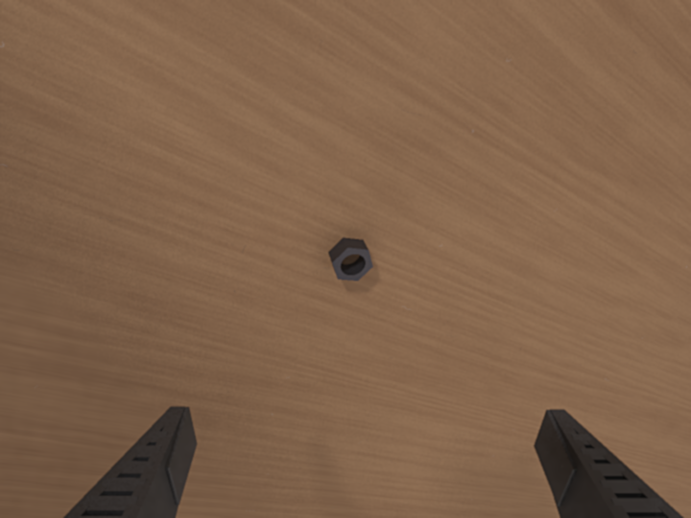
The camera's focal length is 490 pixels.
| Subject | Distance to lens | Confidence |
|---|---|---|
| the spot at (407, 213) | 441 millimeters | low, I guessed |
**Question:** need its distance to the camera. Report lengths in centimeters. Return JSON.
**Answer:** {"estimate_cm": 20.6}

